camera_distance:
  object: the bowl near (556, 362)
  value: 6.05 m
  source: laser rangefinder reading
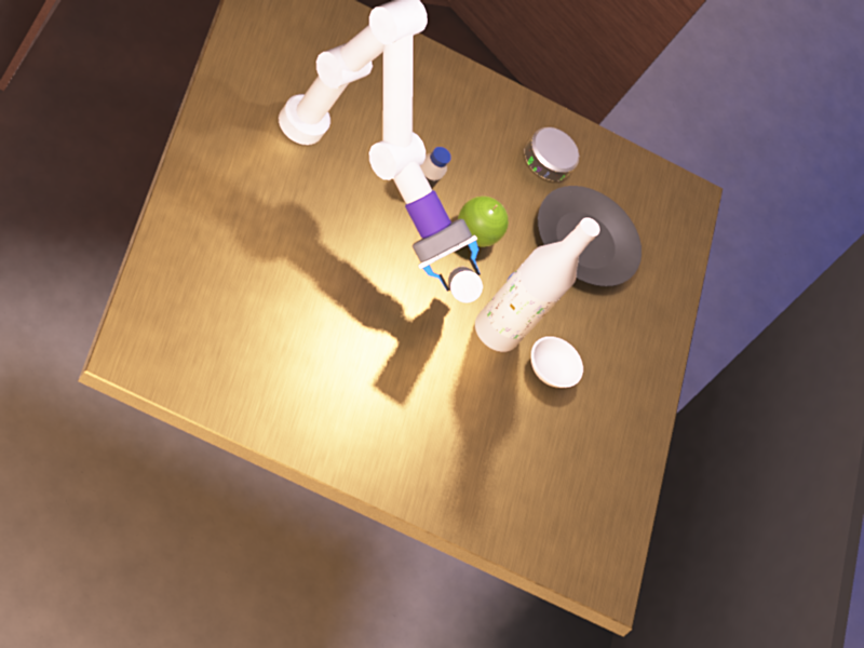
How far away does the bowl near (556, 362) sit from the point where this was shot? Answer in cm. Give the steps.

Depth = 605.0 cm (your figure)
No estimate is needed, so the answer is 605.0 cm.
